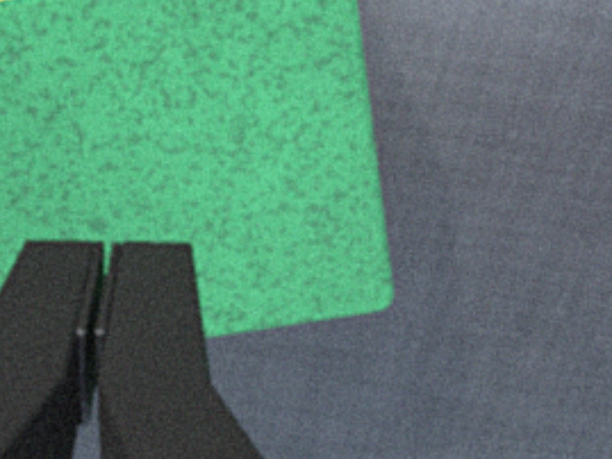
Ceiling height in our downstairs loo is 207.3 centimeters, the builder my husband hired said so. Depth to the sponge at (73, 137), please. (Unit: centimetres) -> 14.4 centimeters
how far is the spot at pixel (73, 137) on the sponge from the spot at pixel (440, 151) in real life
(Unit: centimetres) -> 8.3 centimeters
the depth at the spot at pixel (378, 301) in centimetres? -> 16.6 centimeters
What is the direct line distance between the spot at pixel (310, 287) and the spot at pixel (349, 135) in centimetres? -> 3.1 centimeters
